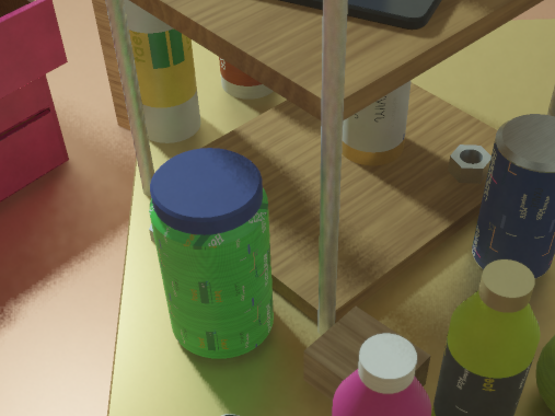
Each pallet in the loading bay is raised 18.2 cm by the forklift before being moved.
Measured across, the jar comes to 7.6 cm.
